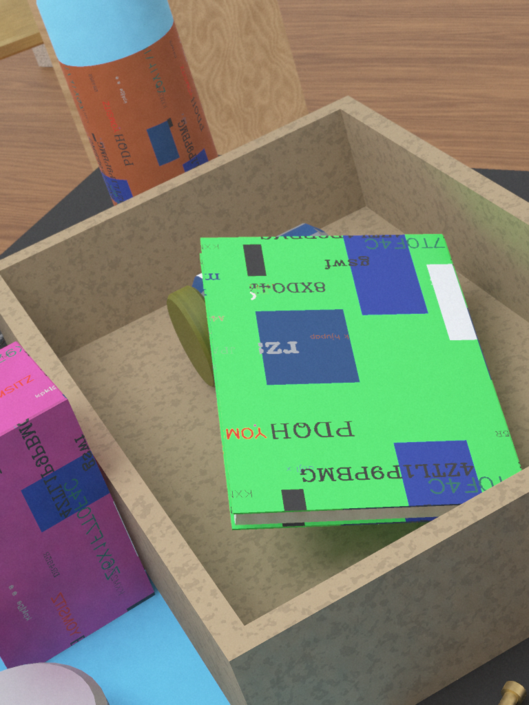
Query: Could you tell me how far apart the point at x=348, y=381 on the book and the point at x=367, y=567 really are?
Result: About 148 mm.
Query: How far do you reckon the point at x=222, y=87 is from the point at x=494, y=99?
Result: They're about 604 mm apart.
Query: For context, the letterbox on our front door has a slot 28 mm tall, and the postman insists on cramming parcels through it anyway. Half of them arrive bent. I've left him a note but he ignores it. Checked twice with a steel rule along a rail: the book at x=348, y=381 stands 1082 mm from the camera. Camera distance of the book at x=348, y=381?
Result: 1082 mm from the camera.
